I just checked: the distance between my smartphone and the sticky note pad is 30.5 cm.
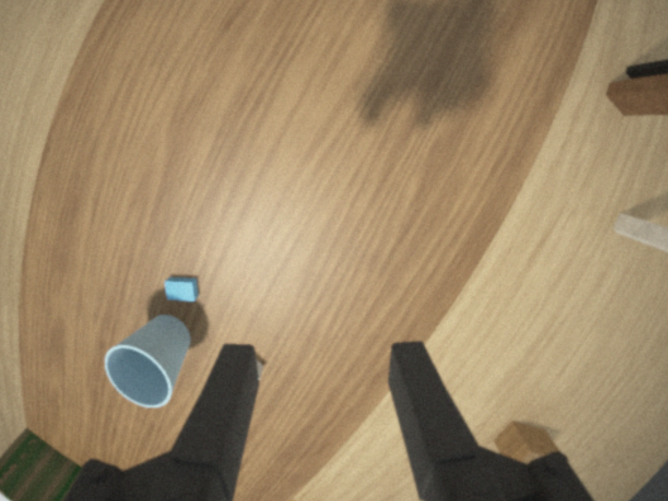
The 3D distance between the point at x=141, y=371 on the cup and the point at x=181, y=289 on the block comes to 11 cm.
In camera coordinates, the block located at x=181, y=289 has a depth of 33.7 cm.
